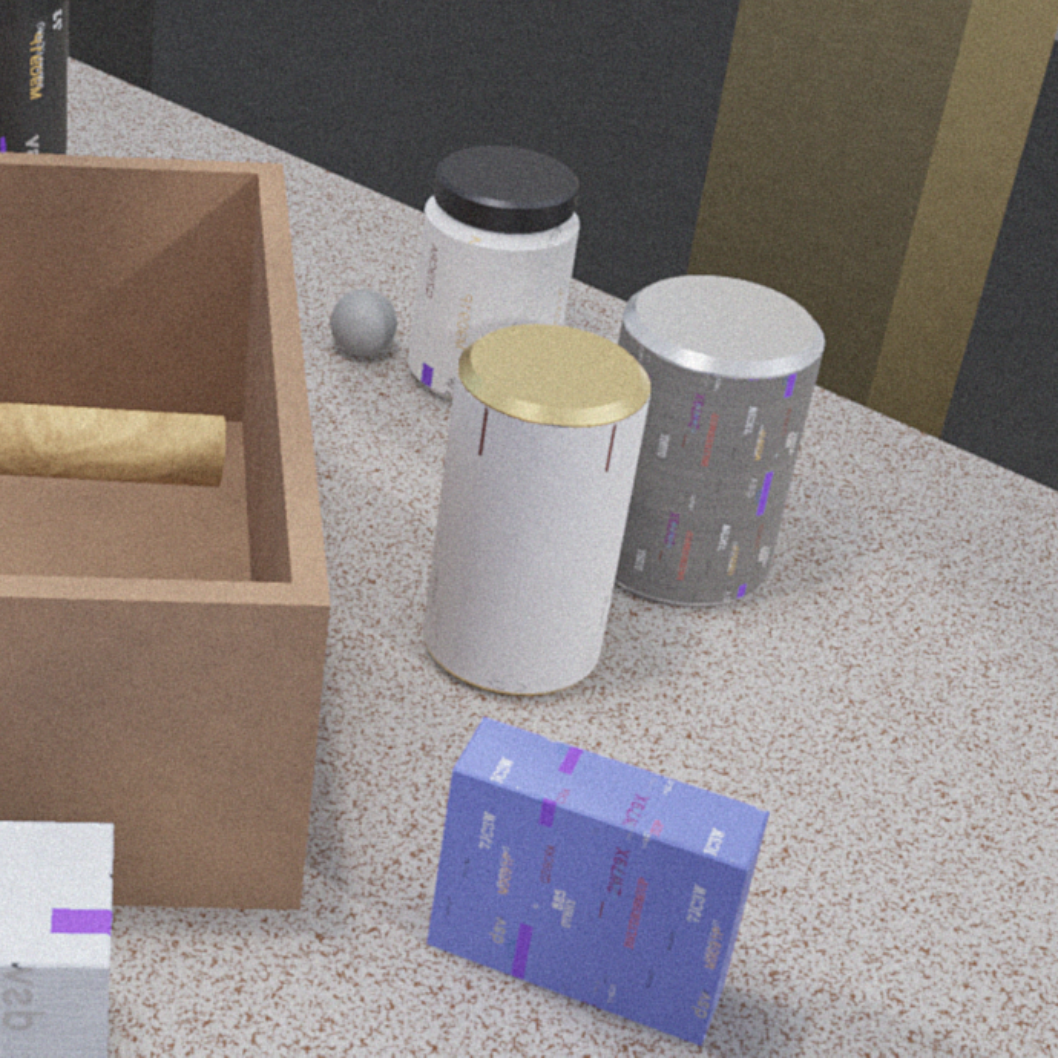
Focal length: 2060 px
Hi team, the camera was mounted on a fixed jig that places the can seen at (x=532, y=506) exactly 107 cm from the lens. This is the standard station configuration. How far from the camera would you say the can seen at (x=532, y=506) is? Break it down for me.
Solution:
Depth ≈ 107.0 cm (as stated)
There's nothing to calculate: the depth is 107.0 cm.
